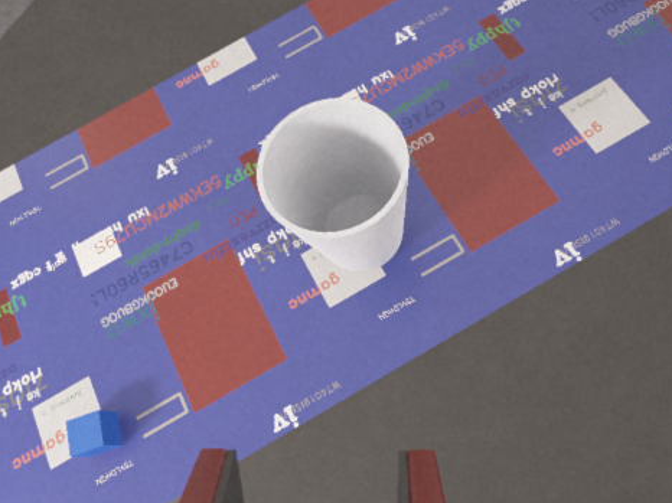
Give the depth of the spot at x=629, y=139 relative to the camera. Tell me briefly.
Around 14.7in.
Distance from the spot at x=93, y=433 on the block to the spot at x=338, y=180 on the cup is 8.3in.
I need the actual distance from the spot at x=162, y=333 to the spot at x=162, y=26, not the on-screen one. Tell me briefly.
Straight line: 9.8in.
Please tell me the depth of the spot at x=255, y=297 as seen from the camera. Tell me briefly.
15.4in.
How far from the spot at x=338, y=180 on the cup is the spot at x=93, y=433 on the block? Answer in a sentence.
You said it's 8.3in.
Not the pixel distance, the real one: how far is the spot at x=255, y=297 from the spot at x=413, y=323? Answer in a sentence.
It comes to 4.1in.
